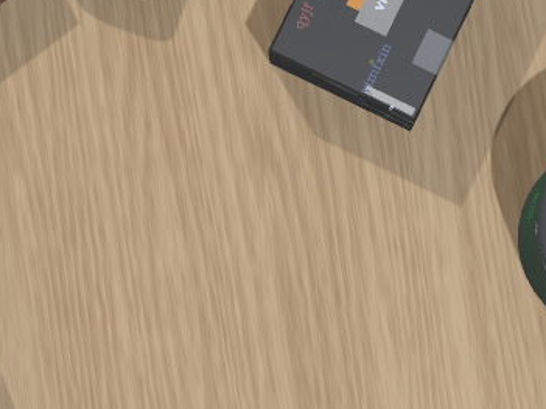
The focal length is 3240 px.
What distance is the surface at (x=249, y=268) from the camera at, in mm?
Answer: 938 millimeters or so.
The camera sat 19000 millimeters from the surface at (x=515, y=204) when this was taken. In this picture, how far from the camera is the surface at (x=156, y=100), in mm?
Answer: The depth is 941 millimeters.
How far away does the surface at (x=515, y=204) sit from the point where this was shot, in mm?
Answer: 19000 millimeters can't be right. It looks like about 938 millimeters.
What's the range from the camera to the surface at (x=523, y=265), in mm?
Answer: Approximately 930 millimeters.
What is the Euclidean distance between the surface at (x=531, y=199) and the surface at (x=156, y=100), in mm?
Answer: Approximately 115 millimeters.
